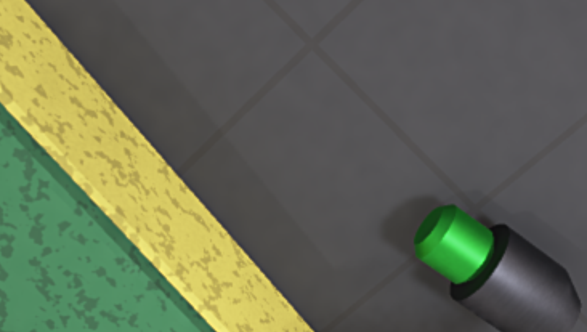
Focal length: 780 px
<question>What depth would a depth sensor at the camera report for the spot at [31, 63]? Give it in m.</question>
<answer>Depth: 0.15 m.</answer>
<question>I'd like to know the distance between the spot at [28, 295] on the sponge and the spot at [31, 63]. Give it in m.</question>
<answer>Looks like 0.041 m.</answer>
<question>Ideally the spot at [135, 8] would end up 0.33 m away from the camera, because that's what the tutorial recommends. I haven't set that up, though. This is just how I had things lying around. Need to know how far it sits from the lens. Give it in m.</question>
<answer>About 0.16 m from the camera.</answer>
